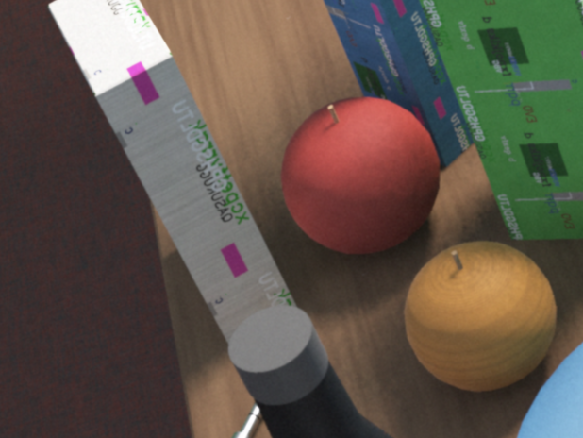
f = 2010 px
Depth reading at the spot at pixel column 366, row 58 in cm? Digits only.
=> 105.2
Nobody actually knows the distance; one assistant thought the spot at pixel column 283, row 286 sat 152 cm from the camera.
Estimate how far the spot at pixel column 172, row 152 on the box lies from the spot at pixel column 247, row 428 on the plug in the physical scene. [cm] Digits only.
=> 13.8
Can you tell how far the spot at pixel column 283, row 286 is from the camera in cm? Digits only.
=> 101.8
